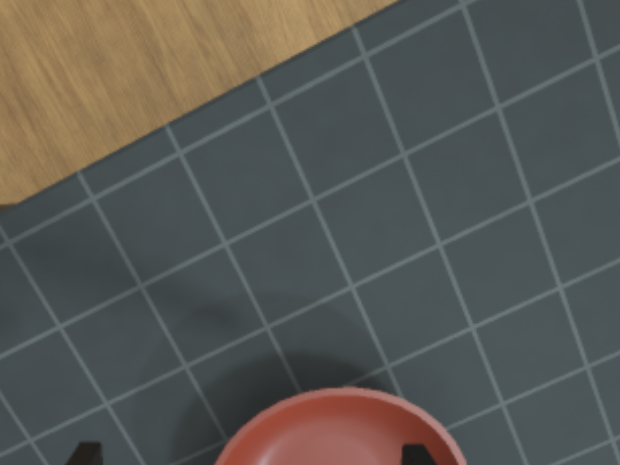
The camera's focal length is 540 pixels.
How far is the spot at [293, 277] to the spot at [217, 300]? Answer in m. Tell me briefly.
approx 0.032 meters

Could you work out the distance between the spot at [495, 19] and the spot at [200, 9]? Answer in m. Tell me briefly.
Around 0.976 meters.

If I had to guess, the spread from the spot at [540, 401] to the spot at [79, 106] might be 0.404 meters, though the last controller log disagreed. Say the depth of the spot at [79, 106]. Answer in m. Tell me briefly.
Roughly 1.076 meters from the viewpoint.

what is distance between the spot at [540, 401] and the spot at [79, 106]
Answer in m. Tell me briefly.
Somewhere around 1.055 meters.

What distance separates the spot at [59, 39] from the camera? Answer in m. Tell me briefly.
Around 1.063 meters.

